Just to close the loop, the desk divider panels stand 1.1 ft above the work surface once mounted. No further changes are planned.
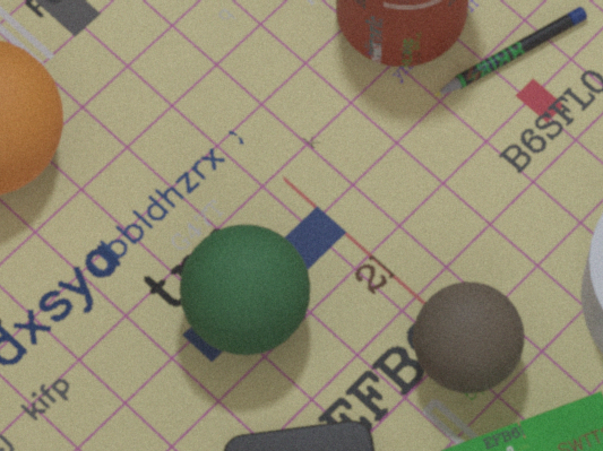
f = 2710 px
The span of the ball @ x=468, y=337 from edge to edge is 0.2 ft.
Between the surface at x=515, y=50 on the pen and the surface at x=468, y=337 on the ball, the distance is 0.6 ft.
